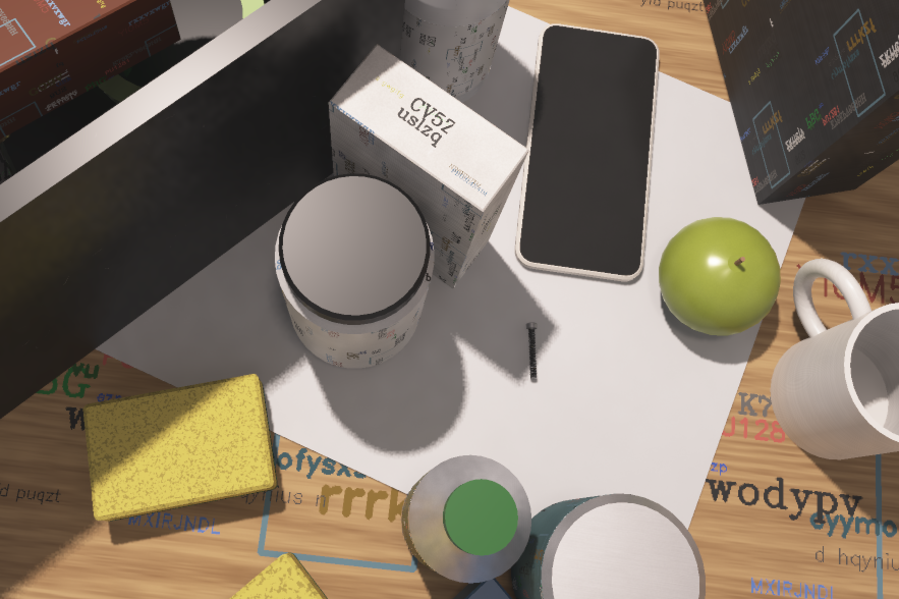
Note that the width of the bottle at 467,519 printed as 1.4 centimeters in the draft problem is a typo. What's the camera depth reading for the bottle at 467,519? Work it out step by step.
Physical span ≈ 5.6 cm
Edges: (423, 565), (513, 475)
Span in pixels = √((513 − 423)² + (565 − 475)²) = 127 px
Focal length ≈ 1100 px
Depth = focal length × physical span ÷ span in pixels = 1100 × 5.6 ÷ 127 = 48.5 cm
